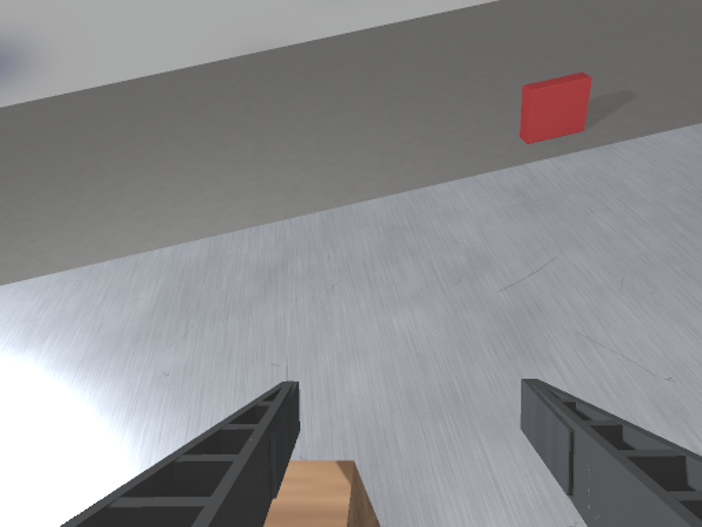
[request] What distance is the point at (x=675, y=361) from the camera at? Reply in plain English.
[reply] It's 213 millimeters away.
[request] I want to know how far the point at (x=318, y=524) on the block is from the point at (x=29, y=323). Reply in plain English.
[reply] Somewhere around 296 millimeters.
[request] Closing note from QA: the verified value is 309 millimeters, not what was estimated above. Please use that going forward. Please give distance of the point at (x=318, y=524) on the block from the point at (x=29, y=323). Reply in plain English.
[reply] 309 millimeters
